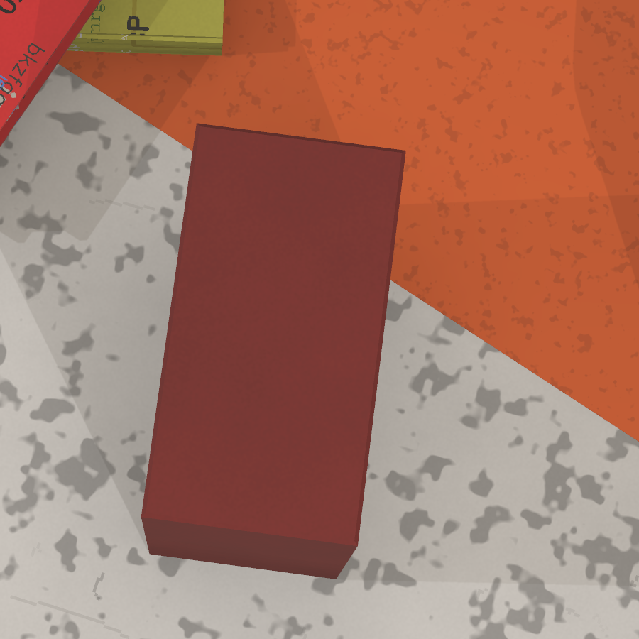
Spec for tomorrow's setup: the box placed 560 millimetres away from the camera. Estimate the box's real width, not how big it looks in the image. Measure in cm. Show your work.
Depth ≈ 44.5 cm
Endpoints: (166, 337), (379, 366)
Size in the image = √((379 - 166)² + (366 - 337)²) = 215 px
Focal length ≈ 2320 px
Actual size = depth · size in the image / focal length = 44.5 · 215 / 2320 = 4.1 cm
